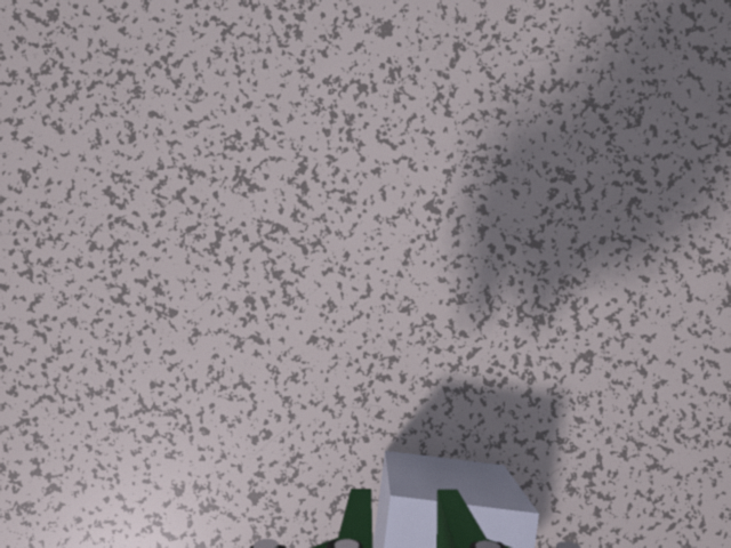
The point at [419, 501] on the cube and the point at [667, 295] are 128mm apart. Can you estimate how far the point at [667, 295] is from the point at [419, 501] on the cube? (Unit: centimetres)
12.8 cm
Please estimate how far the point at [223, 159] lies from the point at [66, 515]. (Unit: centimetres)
15.2 cm
